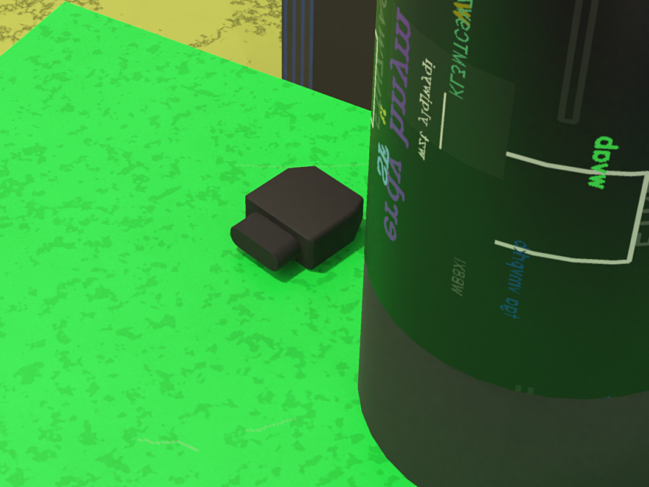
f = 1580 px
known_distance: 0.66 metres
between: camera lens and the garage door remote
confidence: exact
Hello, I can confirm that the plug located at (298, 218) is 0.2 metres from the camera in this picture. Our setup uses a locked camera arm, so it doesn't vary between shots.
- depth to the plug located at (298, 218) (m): 0.2
